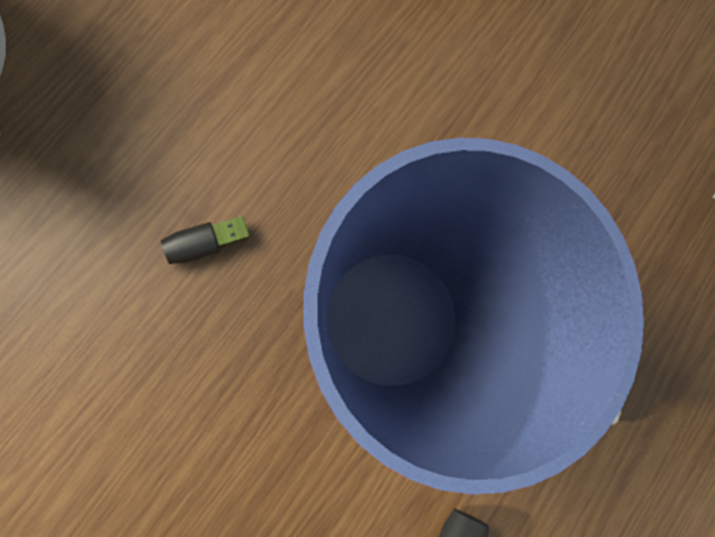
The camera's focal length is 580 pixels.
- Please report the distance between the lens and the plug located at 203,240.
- around 8.4 inches
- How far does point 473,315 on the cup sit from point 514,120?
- around 3.6 inches
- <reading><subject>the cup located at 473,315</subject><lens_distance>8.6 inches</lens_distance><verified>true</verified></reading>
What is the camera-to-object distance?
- 8.6 inches
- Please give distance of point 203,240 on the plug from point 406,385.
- around 3.7 inches
